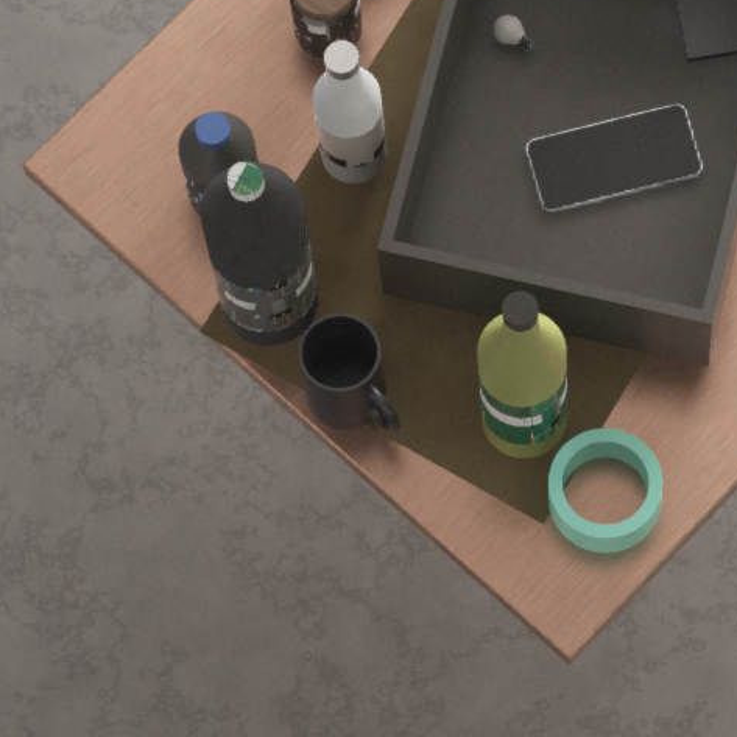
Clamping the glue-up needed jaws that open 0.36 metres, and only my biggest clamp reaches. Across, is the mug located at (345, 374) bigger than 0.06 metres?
yes
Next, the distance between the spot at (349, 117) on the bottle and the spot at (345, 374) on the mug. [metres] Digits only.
0.24
